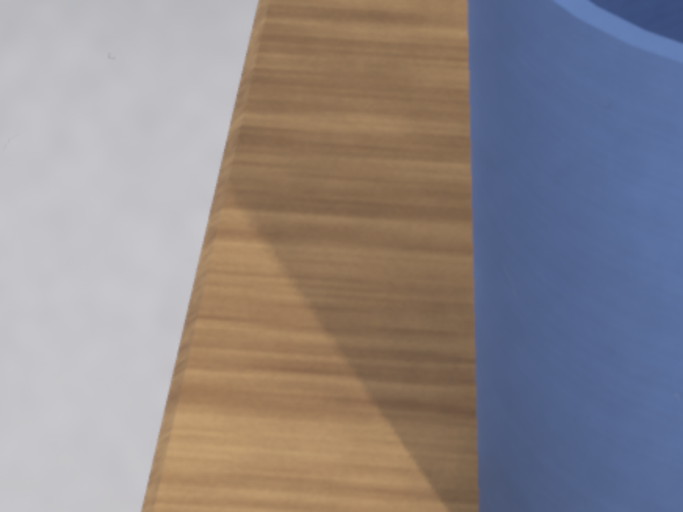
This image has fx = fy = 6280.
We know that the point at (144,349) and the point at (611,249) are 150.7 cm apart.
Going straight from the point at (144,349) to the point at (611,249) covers 150.7 cm.
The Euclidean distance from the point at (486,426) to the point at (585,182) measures 8.1 cm.
